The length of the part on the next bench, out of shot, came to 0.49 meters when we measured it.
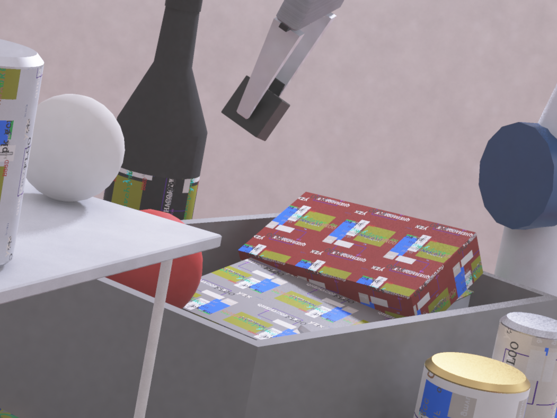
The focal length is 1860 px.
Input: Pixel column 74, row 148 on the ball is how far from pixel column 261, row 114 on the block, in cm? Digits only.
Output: 92.3
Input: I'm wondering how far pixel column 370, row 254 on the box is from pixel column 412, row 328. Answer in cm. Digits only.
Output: 14.4
